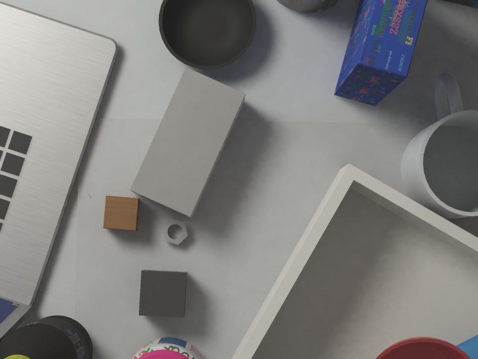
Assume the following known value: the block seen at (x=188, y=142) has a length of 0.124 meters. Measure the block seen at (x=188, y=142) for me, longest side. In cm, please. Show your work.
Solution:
Actual span = 12.4 cm (your figure)
So the length is 12.4 cm.
